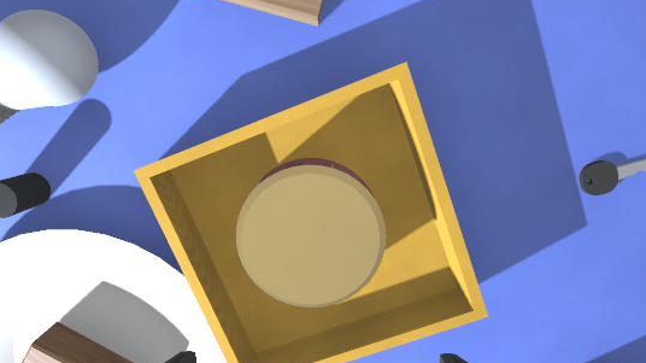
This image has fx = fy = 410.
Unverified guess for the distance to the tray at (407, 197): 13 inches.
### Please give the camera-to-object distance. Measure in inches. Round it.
roughly 10 inches

